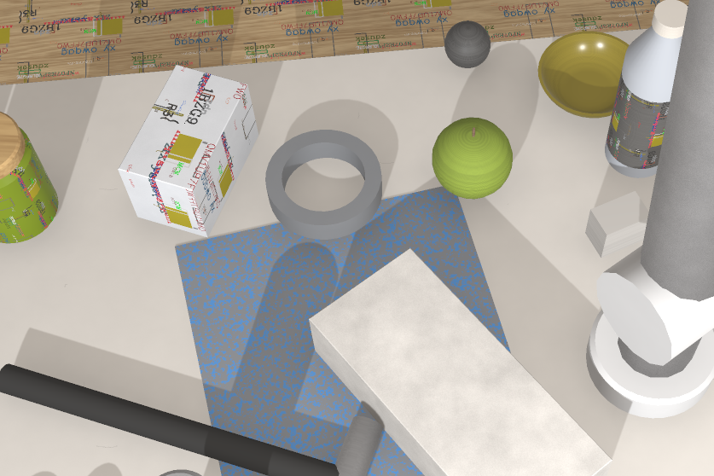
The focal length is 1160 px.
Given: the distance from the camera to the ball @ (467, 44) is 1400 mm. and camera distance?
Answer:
1400 mm
